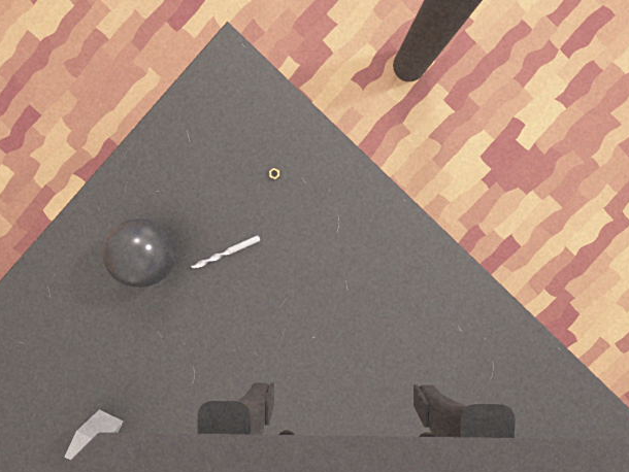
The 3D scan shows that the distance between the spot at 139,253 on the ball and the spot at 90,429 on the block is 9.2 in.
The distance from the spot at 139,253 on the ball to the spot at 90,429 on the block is 9.2 in.
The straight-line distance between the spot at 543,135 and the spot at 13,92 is 67.8 in.
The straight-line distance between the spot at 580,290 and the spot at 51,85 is 73.1 in.
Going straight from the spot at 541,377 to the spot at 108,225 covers 22.2 in.
